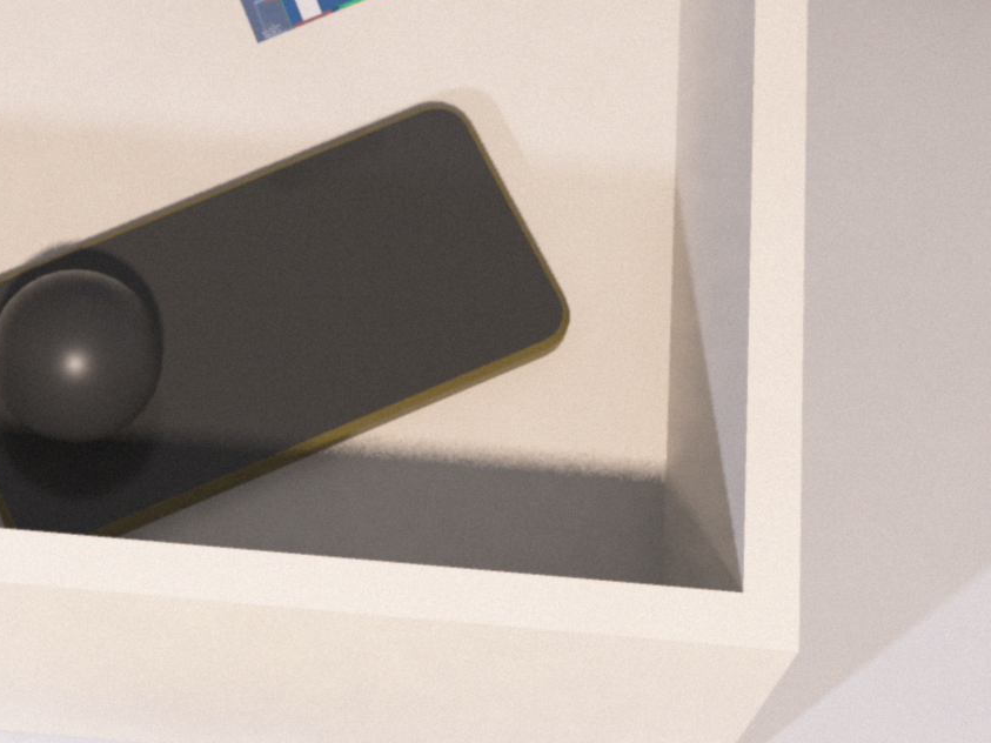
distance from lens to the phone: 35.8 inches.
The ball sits 33.6 inches from the camera.
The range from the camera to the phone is 35.8 inches.
